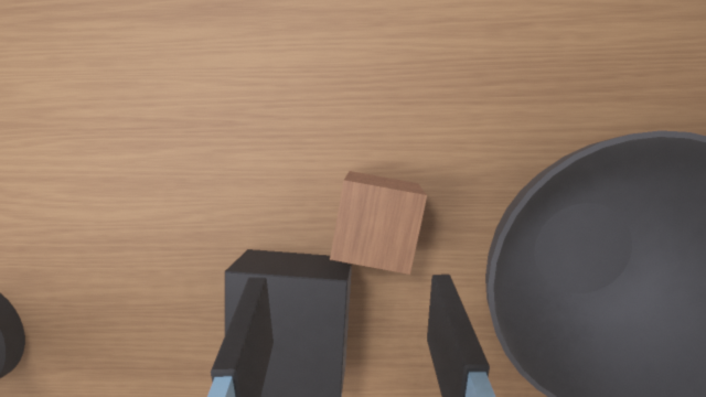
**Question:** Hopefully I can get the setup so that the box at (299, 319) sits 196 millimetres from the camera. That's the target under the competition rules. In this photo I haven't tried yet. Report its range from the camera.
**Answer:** 247 millimetres.

